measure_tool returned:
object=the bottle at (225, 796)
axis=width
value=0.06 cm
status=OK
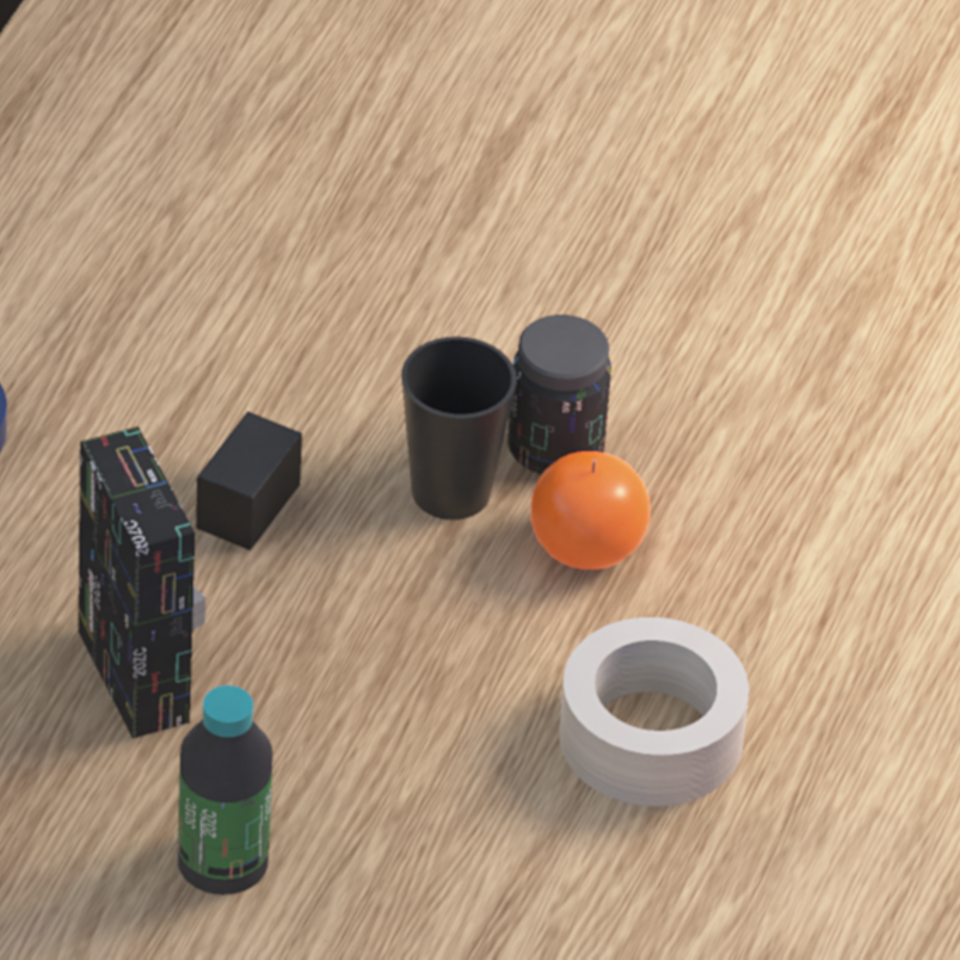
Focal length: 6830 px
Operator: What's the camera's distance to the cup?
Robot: ~4.29 meters
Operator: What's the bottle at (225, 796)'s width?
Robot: That 0.06 cm doesn't fit this picture. I'd estimate 0.06 meters.
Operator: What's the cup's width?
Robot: ~0.06 meters
